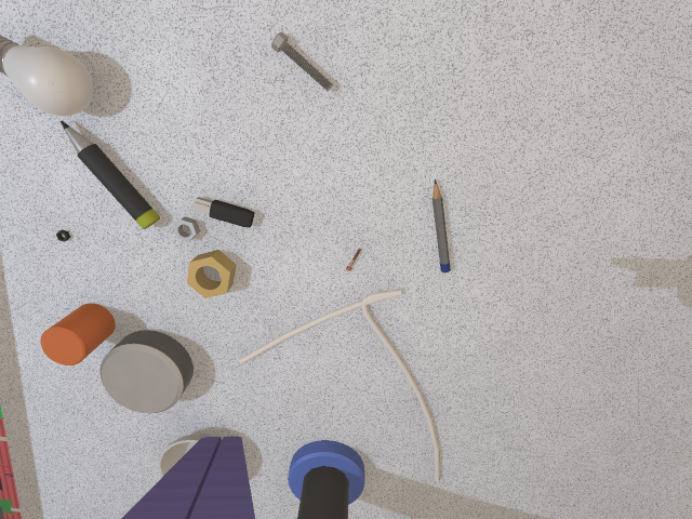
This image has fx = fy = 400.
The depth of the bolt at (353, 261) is 0.382 metres.
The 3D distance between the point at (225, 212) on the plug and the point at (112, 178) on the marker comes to 0.099 metres.
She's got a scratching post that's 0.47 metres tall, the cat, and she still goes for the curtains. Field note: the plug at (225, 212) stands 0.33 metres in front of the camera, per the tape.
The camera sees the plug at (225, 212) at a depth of 0.33 metres.
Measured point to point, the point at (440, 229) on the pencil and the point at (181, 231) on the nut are 0.221 metres apart.
